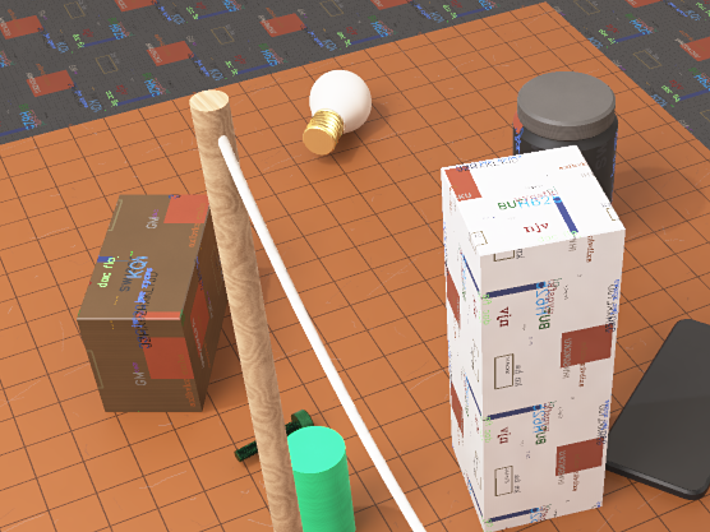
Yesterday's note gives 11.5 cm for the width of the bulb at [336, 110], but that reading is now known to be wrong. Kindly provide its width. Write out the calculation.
Depth: about 100.0 cm
Endpoints: (312, 91), (352, 131)
Apparent size = sqrt((352 - 312)^2 + (131 - 91)^2) = 57 px
Focal length: about 1310 px
True size = depth * apparent size / focal length = 100.0 * 57 / 1310 = 4.4 cm
